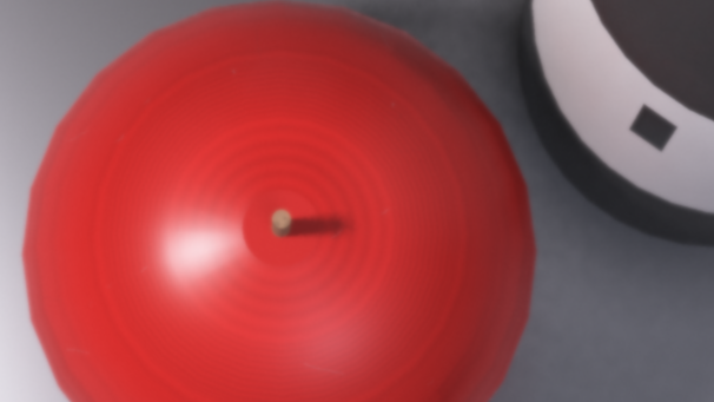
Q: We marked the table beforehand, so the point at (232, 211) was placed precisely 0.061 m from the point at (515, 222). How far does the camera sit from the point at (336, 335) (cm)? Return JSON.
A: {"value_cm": 88.5}
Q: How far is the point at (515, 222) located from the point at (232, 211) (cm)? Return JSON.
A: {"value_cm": 6.1}
